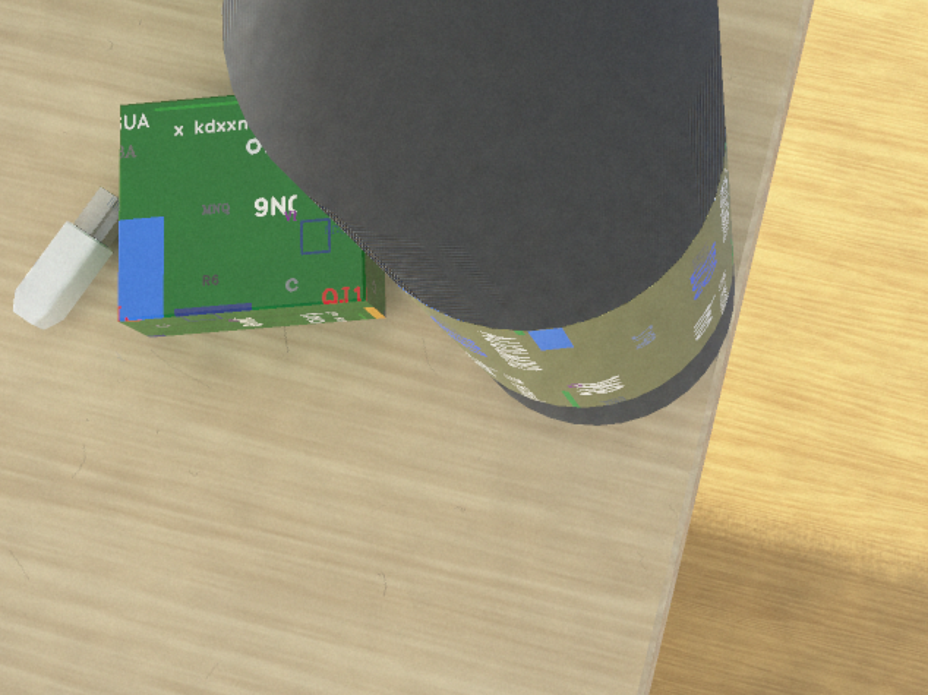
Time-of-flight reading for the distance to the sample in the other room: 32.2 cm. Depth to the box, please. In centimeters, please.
The box sits about 48.3 cm away.
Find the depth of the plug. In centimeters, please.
Roughly 49.7 cm from the viewpoint.
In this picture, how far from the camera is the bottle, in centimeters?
Its depth is about 23.6 cm.
